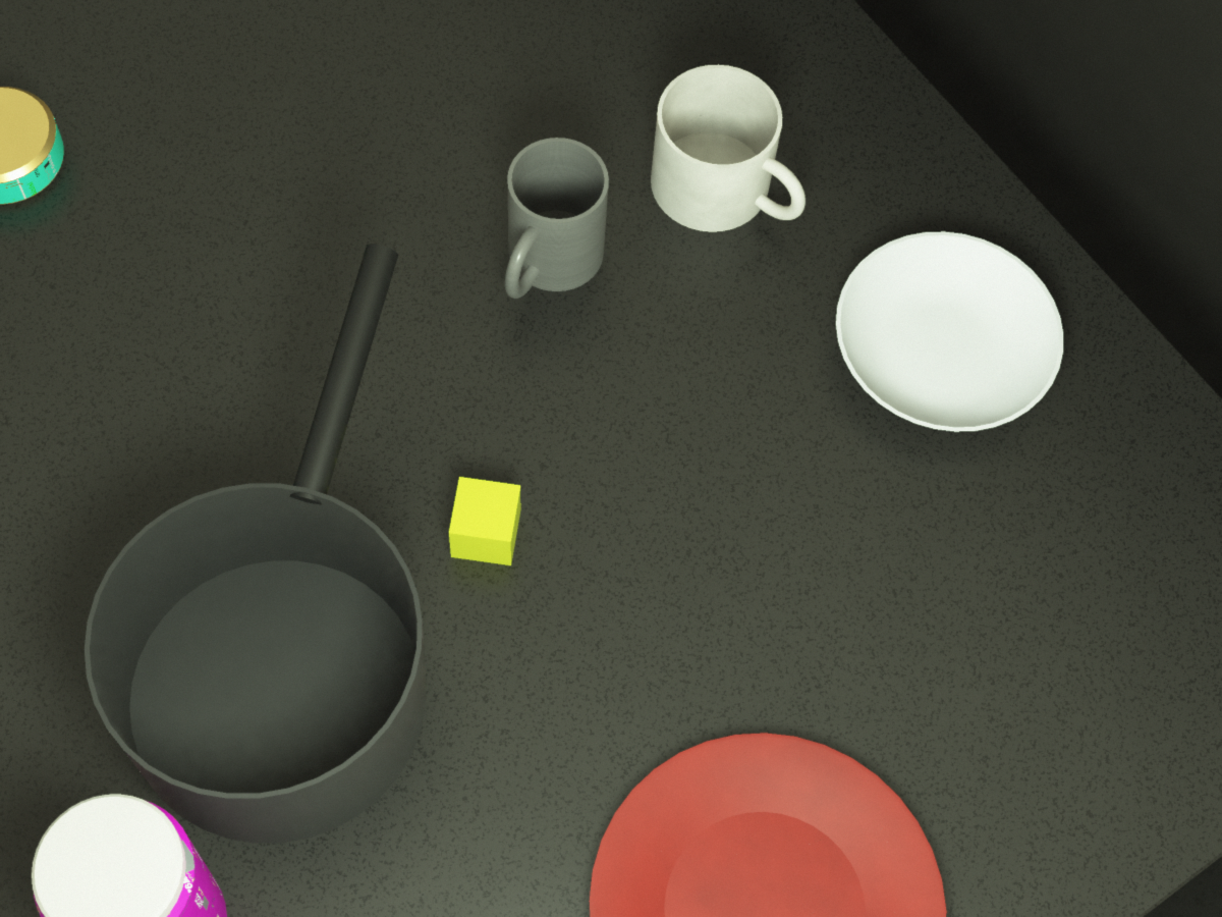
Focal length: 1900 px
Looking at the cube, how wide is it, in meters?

0.04 meters wide.

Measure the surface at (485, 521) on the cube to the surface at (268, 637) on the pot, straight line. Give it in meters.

The distance is about 0.16 meters.

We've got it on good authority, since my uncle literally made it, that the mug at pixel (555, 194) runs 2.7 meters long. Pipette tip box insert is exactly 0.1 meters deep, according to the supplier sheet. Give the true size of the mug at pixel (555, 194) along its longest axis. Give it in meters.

About 0.11 meters, going by the photo. Is 2.7 meters a typo?

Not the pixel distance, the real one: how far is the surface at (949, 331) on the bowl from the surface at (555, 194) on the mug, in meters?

About 0.3 meters apart.

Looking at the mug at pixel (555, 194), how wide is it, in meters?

0.07 meters wide.

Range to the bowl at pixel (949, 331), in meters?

The camera is 1.37 meters from the bowl at pixel (949, 331).

